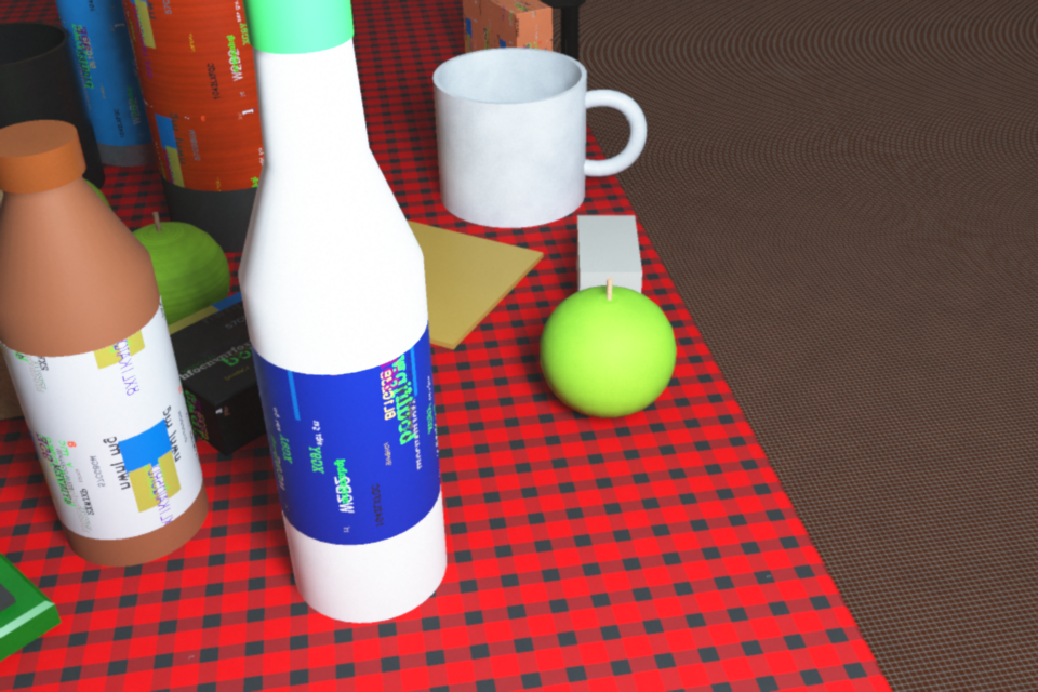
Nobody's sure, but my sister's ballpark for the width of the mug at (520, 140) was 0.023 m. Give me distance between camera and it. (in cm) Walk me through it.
True size ≈ 12.5 cm
Opposite edges: (437, 142), (646, 128)
Size in the image = sqrt((646 - 437)^2 + (142 - 128)^2) = 209 px
Focal length ≈ 1130 px
Depth = focal length * true size / size in the image = 1130 * 12.5 / 209 = 67.6 cm
